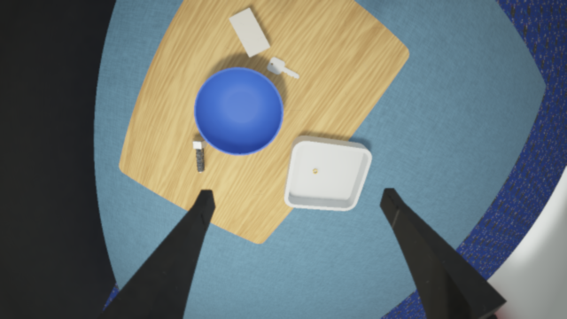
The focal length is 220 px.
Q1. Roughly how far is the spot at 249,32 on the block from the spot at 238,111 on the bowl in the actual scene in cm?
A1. In the real scene, the spot at 249,32 on the block and the spot at 238,111 on the bowl are separated by 13.6 centimeters, point to point.

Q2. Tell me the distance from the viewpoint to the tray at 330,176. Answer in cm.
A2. Along the camera's viewing axis, the tray at 330,176 is 43.9 centimeters out.

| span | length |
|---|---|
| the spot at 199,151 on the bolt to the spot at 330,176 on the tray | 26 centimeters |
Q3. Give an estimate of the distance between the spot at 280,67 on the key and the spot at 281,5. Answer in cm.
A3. In the real scene, the spot at 280,67 on the key and the spot at 281,5 are separated by 10.9 centimeters, point to point.

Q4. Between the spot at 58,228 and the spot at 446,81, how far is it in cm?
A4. The spot at 446,81 and the spot at 58,228 are 117.5 centimeters apart.

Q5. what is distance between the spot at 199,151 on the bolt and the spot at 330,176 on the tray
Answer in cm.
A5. As the crow flies, the spot at 199,151 on the bolt to the spot at 330,176 on the tray is 26 centimeters.

